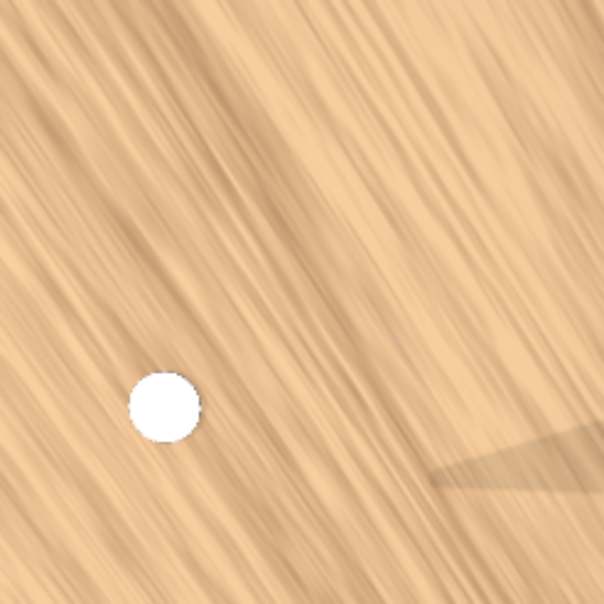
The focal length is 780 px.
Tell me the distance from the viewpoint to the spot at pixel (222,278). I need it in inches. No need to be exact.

9

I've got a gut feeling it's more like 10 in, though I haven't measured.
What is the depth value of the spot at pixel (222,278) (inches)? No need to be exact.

9

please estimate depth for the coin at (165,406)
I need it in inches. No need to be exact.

9

